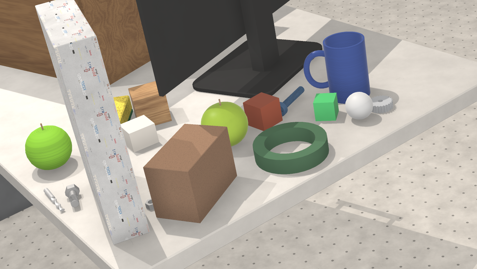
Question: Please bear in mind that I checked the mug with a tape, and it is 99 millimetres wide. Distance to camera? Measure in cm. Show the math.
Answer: Actual size ≈ 9.9 cm (as stated)
Opposite edges: (304, 72), (367, 65)
Size in pixels = sqrt((367 - 304)^2 + (72 - 65)^2) = 63 px
Focal length ≈ 830 px
Distance = focal length * actual size / size in pixels = 830 * 9.9 / 63 = 130.4 cm
